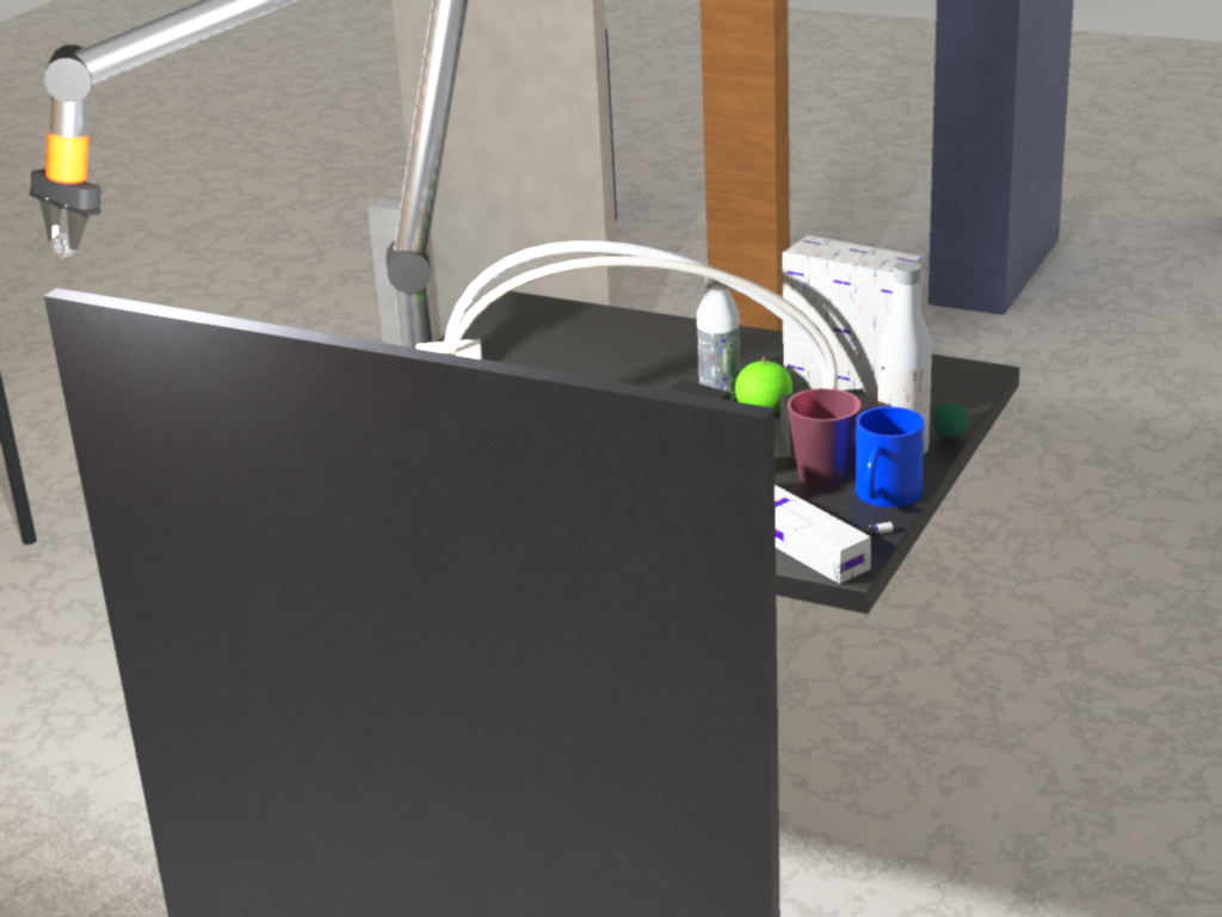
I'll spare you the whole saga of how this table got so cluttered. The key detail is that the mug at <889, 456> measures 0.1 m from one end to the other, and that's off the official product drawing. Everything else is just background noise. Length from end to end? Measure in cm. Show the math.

Real span ≈ 10.0 cm (your figure)
There's nothing to calculate: the length is 10.0 cm.
